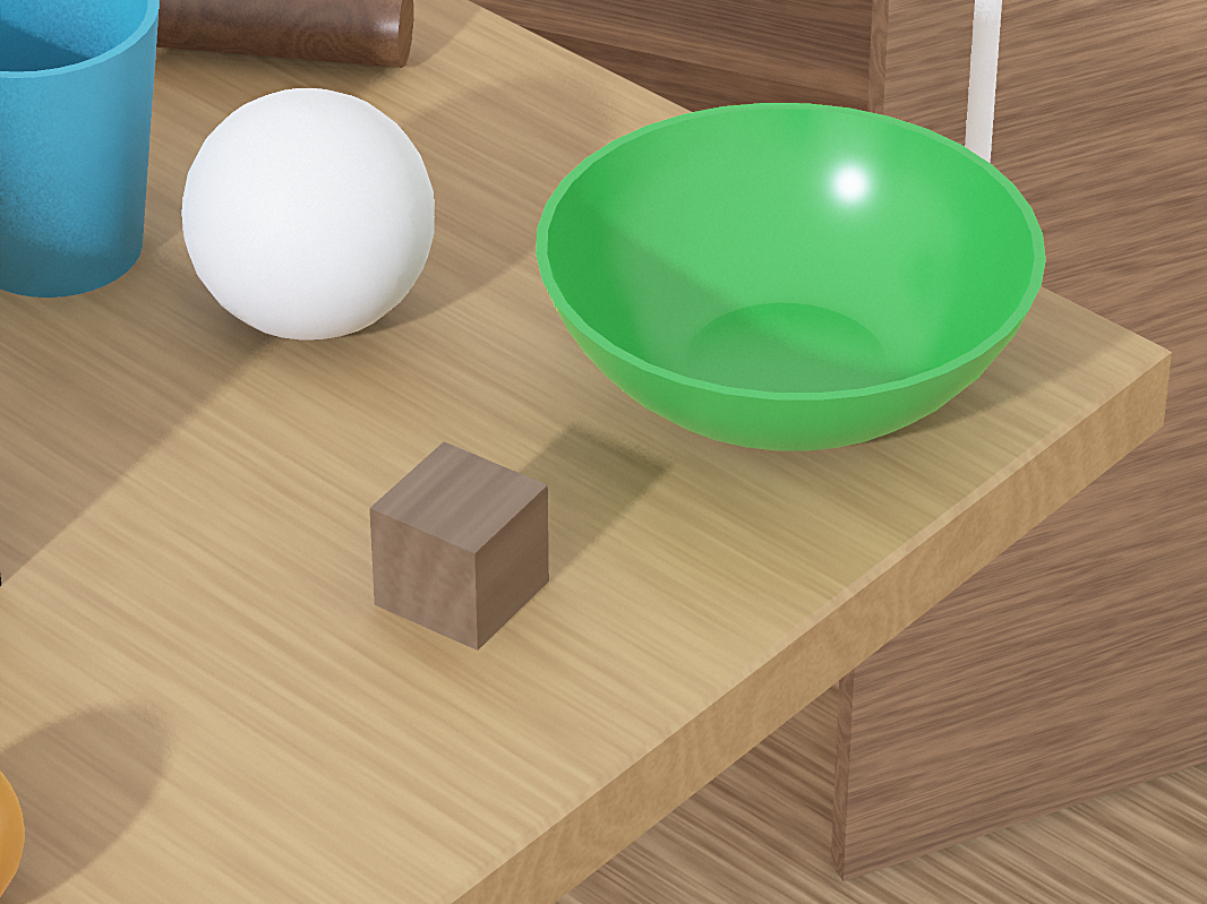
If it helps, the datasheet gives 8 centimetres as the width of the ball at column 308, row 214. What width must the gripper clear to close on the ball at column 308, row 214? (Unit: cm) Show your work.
Actual size = 8.0 cm (as stated)
No estimate is needed, so the answer is 8.0 cm.
